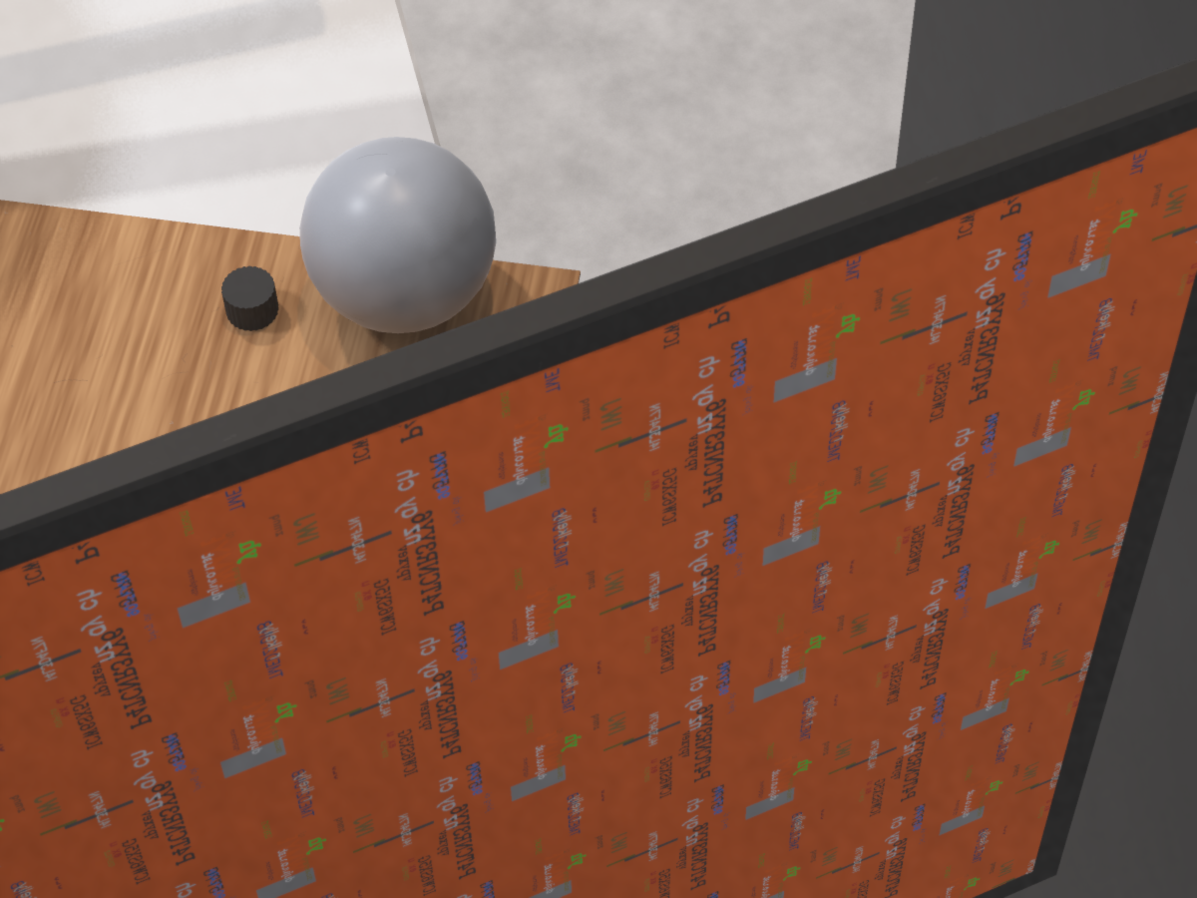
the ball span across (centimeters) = 6.4
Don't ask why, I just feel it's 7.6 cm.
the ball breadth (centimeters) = 6.4
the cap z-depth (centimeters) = 92.2
